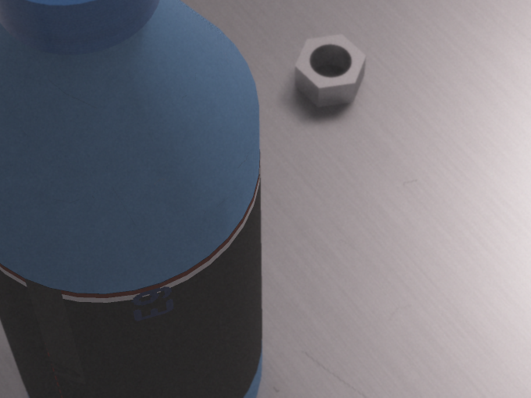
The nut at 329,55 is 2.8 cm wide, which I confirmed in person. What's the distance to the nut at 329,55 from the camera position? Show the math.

Physical size ≈ 2.8 cm (your figure)
Endpoints: (295, 70), (364, 70)
Apparent size = 364 - 295 = 69 px
Focal length ≈ 1330 px
Distance = focal length × physical size / apparent size = 1330 × 2.8 / 69 = 54.0 cm
